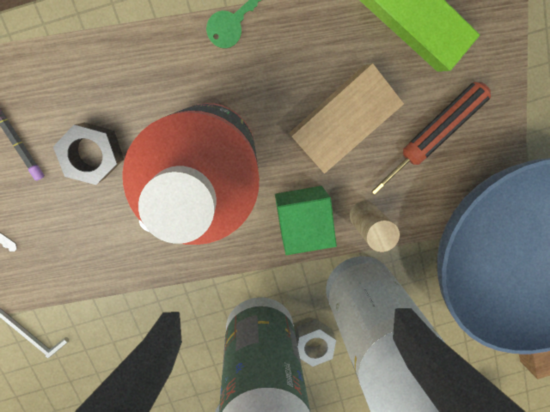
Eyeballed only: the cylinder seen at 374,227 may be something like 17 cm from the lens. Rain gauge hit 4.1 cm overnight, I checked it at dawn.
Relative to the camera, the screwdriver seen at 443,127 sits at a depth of 31.3 cm.
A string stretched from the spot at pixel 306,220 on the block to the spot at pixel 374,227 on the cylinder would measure 4.8 cm.
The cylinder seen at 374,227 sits 29.5 cm from the camera.
